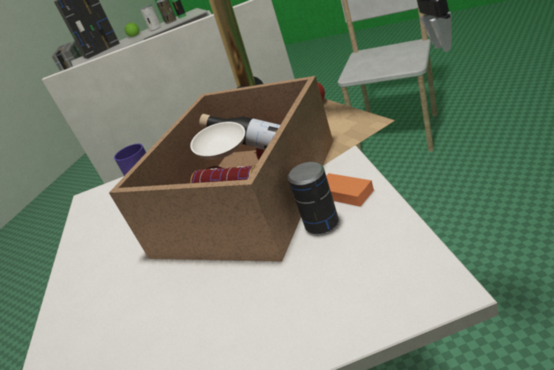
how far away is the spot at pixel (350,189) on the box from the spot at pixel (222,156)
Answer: 26 cm
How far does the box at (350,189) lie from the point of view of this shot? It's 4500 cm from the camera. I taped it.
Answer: Roughly 90 cm. The 4500 cm figure must have the wrong number or unit.
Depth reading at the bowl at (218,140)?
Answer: 101.1 cm
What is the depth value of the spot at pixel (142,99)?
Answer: 154.3 cm
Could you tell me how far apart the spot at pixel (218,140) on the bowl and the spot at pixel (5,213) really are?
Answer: 290.7 cm
